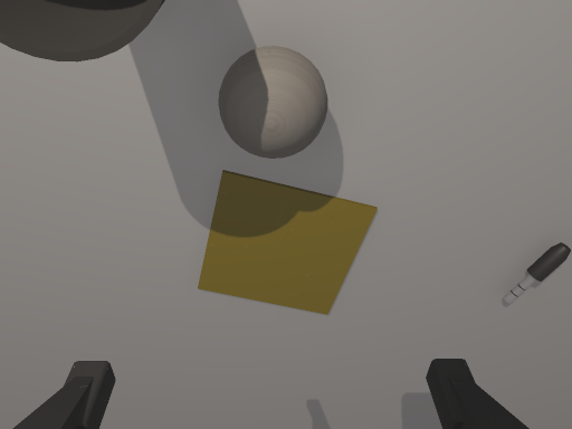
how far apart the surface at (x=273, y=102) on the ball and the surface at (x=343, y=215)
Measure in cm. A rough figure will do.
About 12 cm
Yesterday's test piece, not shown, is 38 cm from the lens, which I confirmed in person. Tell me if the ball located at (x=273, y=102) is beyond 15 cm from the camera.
Yes
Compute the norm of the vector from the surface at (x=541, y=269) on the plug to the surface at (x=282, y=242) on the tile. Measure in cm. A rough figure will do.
About 19 cm
